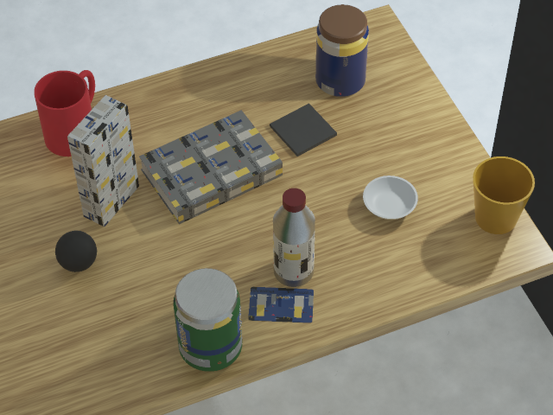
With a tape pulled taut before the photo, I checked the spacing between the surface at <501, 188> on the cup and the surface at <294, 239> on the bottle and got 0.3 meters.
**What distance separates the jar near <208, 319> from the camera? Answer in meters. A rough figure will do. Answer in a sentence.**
The distance between the lens and the jar near <208, 319> is 1.4 meters.

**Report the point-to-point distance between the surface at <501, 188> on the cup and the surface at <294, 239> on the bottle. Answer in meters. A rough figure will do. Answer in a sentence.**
The Euclidean distance from the surface at <501, 188> on the cup to the surface at <294, 239> on the bottle measures 0.3 meters.

